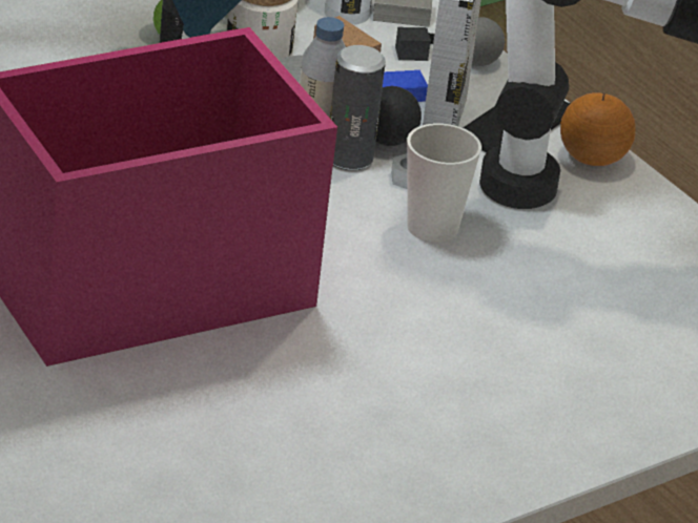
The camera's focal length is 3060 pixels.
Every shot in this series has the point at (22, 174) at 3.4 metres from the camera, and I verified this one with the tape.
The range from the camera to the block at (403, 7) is 4.13 metres.
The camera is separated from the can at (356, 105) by 3.78 metres.
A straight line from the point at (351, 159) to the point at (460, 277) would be 0.25 metres long.
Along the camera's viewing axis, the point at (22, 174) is 3.4 metres out.
